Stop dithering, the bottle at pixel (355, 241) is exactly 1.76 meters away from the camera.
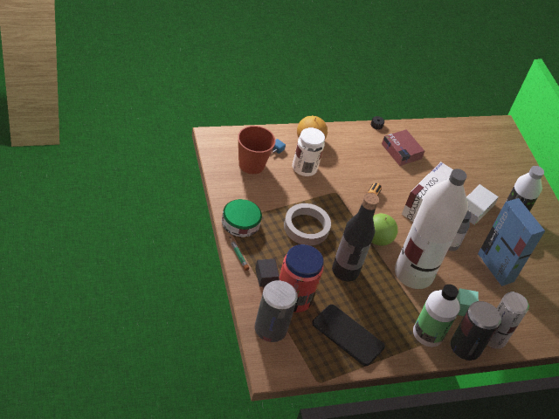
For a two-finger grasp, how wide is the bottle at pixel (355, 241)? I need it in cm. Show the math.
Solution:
Depth: about 176.0 cm, as given
Edge pixels: (344, 232), (372, 241)
Size in pixels = sqrt((372 - 344)^2 + (241 - 232)^2) = 29 px
Focal length: about 880 px
Actual size = depth * size in pixels / focal length = 176.0 * 29 / 880 = 5.8 cm
